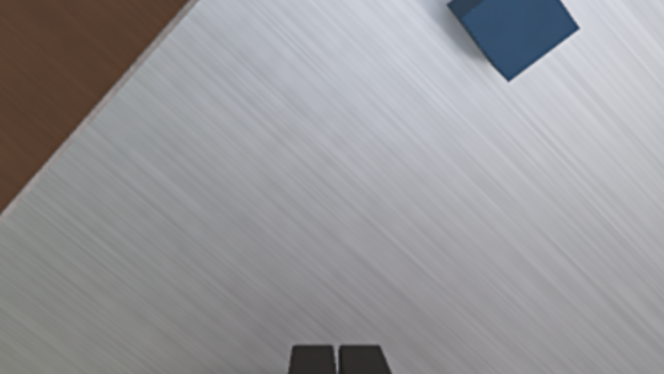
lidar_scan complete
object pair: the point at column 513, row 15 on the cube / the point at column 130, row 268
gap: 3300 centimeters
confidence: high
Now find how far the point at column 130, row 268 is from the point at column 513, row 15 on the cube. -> About 15 centimeters, going by the photo. Is 3300 centimeters a typo?
